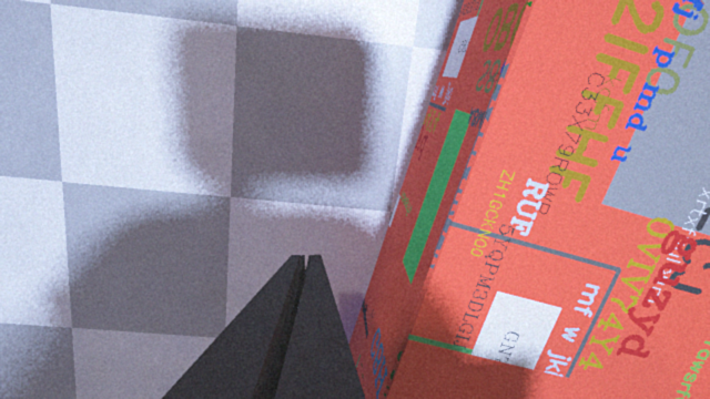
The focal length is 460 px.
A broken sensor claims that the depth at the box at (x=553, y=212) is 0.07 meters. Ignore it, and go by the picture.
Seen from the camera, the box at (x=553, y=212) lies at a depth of 0.09 meters.
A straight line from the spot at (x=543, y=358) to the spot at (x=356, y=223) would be 0.06 meters long.
